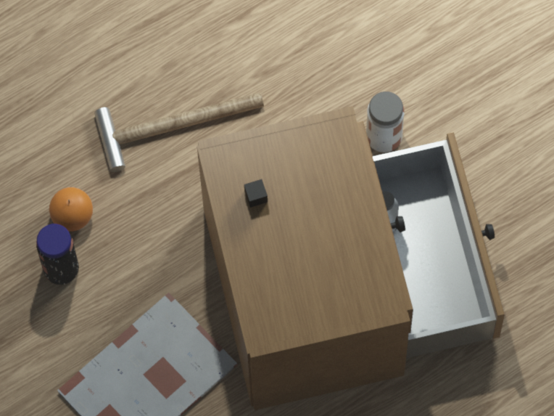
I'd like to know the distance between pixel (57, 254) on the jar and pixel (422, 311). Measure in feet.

2 feet.

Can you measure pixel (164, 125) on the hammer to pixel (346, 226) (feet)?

1.6 feet.

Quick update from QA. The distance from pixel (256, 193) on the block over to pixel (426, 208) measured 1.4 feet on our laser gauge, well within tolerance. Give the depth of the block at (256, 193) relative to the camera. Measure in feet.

14.4 feet.

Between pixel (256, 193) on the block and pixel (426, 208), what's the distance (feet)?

1.4 feet.

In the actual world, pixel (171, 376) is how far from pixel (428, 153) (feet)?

1.8 feet.

